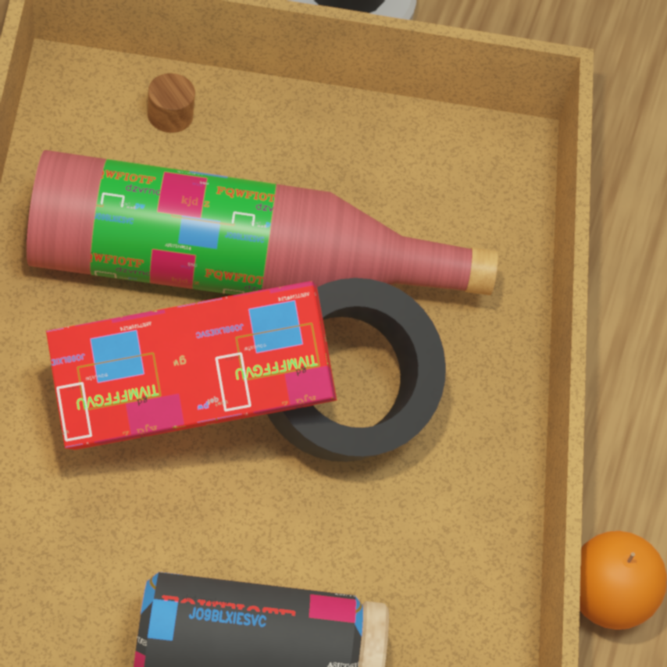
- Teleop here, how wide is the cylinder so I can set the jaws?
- I'd estimate 3.1cm.
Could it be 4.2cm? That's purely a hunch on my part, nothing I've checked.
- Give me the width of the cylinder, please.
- Close to 3.1cm.
